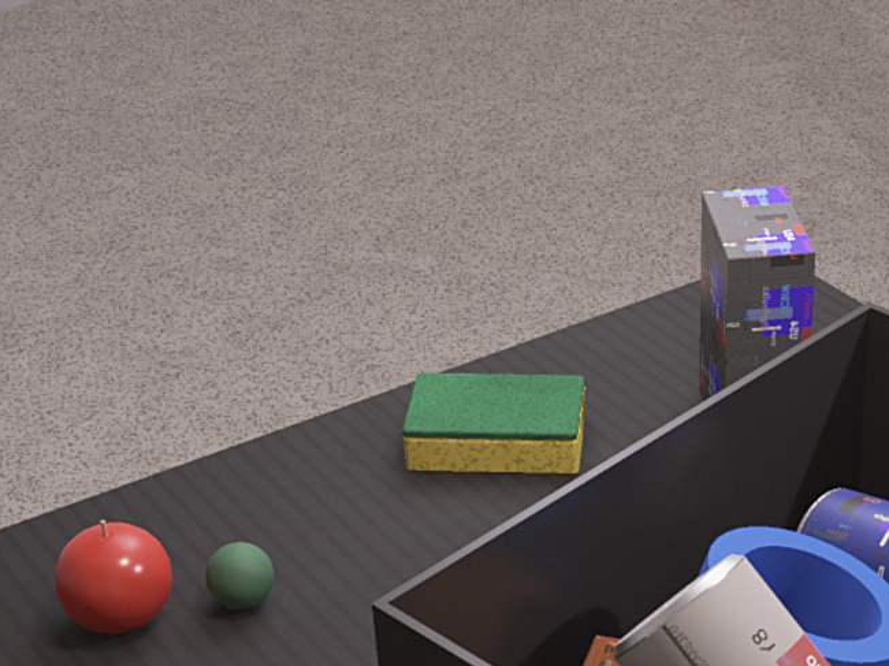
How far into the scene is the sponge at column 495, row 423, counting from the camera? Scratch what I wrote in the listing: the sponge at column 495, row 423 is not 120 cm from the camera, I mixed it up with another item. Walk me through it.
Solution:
Real span ~ 11.6 cm
Opposite edges: (405, 421), (583, 424)
Span in the image = sqrt((583 - 405)**2 + (424 - 421)**2) = 178 px
Focal length ~ 2000 px
Depth = focal length * real span / span in the image = 2000 * 11.6 / 178 = 130.3 cm
